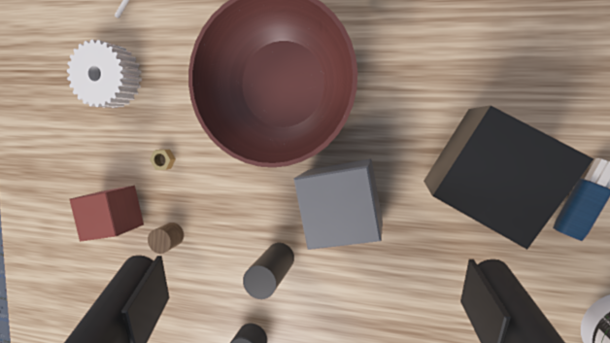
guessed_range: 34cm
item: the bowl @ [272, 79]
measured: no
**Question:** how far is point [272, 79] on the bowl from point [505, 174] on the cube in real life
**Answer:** Roughly 16.6cm.

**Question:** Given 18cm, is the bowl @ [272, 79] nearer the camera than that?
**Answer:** No.

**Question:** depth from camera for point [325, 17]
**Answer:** That's 23.9cm.

